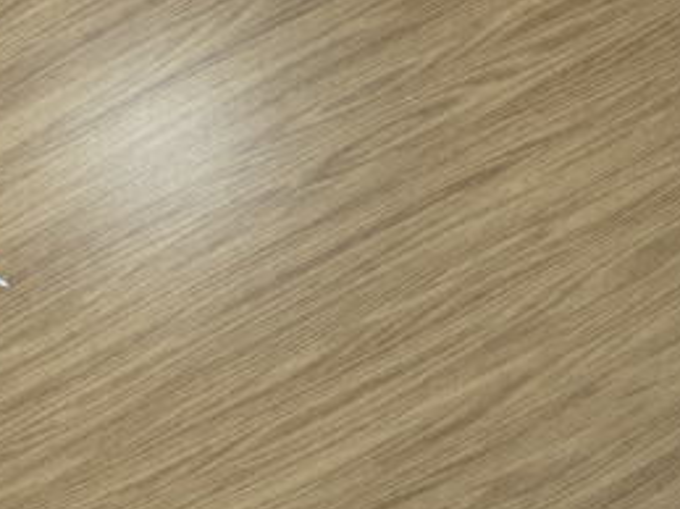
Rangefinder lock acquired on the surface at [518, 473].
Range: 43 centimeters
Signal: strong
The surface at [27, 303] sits 39.4 centimeters from the camera.
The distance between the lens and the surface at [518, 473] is 43 centimeters.
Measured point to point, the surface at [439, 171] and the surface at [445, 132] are 1.9 centimeters apart.
